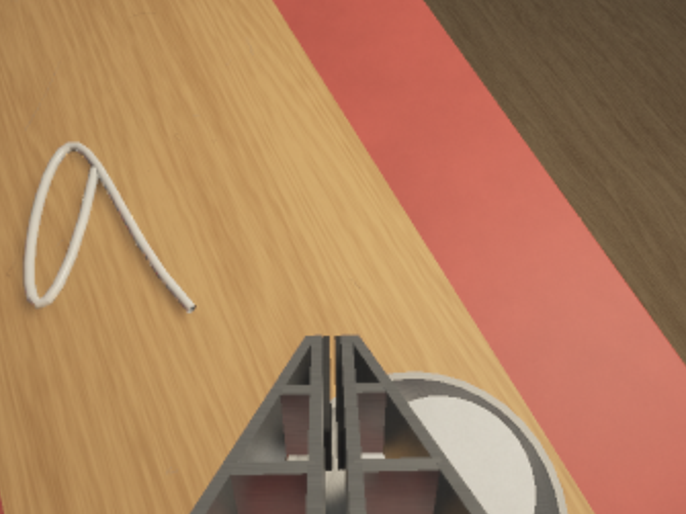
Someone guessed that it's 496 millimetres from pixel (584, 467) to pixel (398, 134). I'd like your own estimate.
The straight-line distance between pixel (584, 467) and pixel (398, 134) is 199 millimetres.
